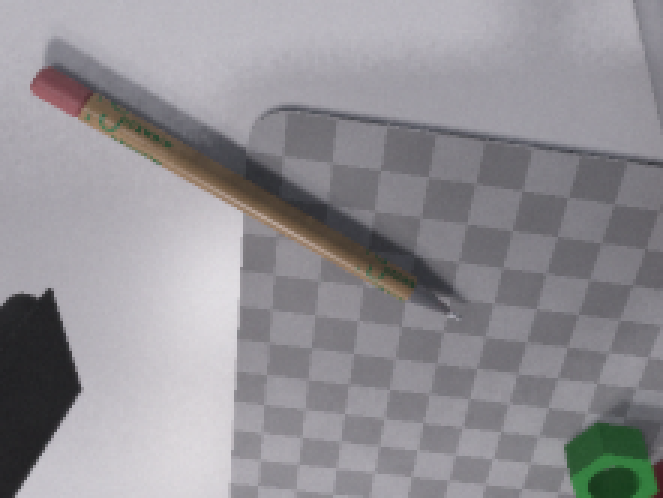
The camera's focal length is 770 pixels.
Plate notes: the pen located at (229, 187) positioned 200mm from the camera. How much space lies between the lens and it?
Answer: 200mm
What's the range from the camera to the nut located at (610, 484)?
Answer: approximately 247mm
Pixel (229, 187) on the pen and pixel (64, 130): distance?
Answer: approximately 44mm
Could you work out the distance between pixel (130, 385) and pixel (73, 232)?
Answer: approximately 56mm
